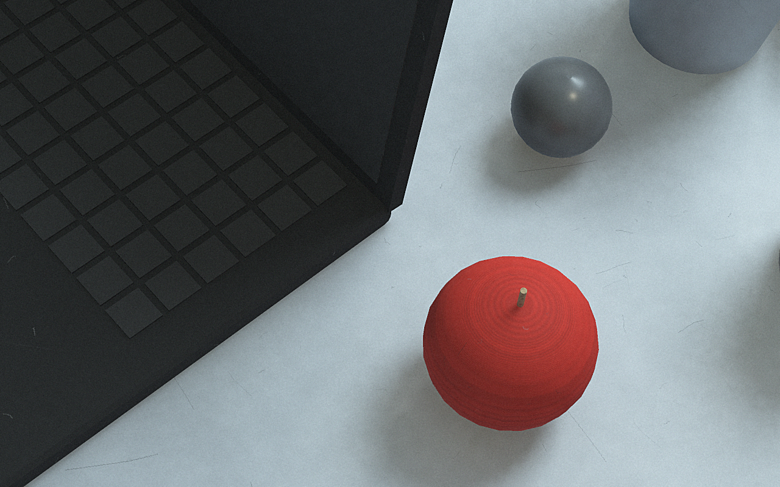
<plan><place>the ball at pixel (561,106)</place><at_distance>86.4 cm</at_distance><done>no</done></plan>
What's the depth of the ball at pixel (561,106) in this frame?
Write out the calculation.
Real size ≈ 4.2 cm
Endpoints: (513, 92), (609, 121)
Size in the image = √((609 - 513)² + (121 - 92)²) = 100 px
Focal length ≈ 1570 px
Depth = focal length × real size / size in the image = 1570 × 4.2 / 100 = 65.9 cm
